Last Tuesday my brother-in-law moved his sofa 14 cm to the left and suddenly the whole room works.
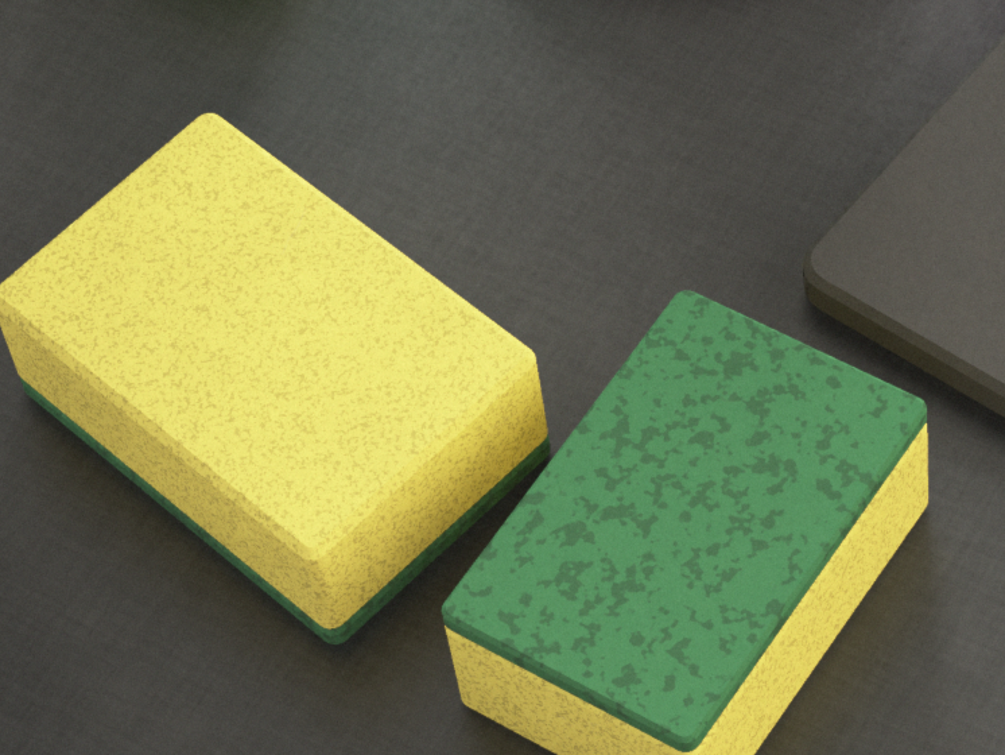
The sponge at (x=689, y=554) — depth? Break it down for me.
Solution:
Real size ≈ 7.3 cm
Opposite edges: (556, 456), (829, 646)
Apparent size = √((829 - 556)² + (646 - 456)²) = 333 px
Focal length ≈ 3760 px
Distance = focal length × real size / apparent size = 3760 × 7.3 / 333 = 82.4 cm
